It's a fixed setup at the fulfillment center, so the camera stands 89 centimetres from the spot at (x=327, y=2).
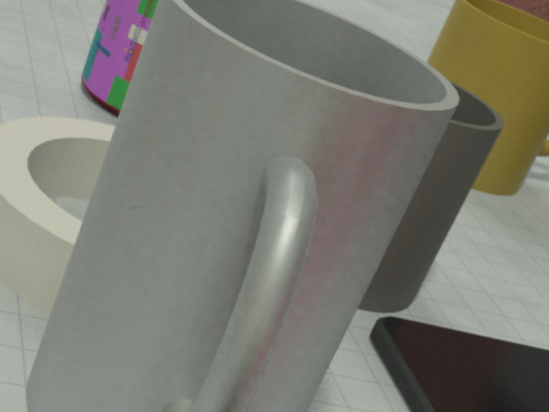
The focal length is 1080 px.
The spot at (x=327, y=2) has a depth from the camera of 89 centimetres.
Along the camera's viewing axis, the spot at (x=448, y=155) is 37.6 centimetres out.
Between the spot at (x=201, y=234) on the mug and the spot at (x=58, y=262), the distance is 9.3 centimetres.
